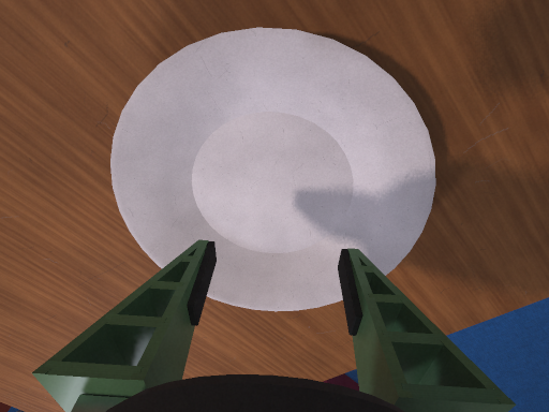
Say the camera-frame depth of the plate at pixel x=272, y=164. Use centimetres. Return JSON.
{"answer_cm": 16}
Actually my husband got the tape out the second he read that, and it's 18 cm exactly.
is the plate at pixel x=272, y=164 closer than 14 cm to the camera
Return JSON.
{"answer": false}
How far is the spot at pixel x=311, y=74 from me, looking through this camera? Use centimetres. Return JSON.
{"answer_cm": 14}
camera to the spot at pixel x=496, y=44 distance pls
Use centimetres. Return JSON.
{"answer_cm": 14}
